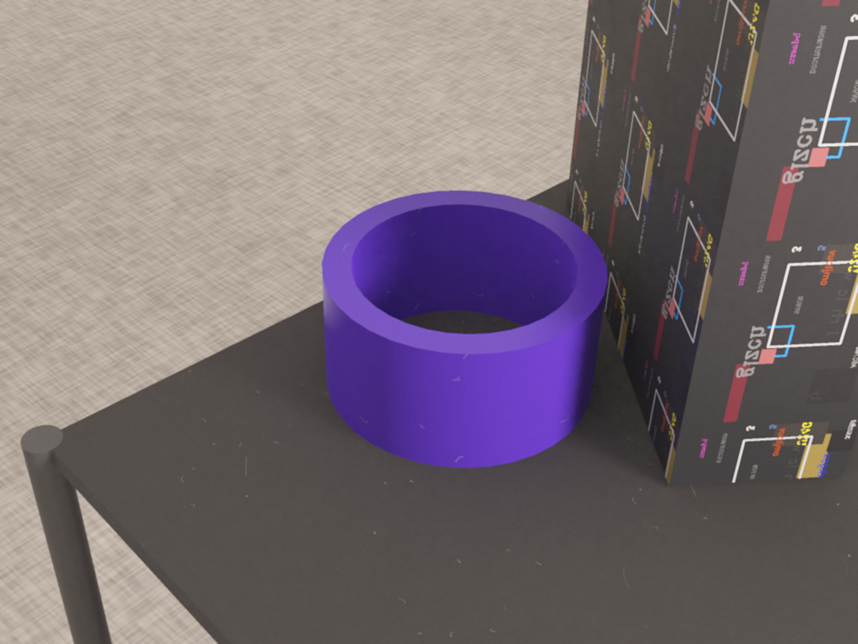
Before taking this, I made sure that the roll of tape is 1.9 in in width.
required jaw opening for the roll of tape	1.9 in
